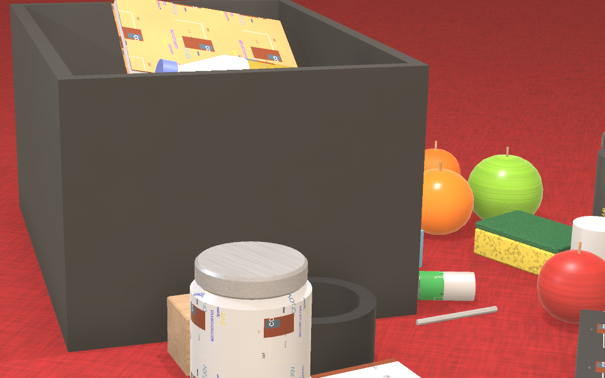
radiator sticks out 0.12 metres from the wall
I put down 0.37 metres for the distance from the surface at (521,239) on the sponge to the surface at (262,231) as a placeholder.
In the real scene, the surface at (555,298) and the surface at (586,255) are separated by 0.05 metres, point to point.
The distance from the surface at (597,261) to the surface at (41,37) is 0.52 metres.
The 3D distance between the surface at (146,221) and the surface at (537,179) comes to 0.49 metres.
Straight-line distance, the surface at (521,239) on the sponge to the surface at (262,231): 0.3 metres.
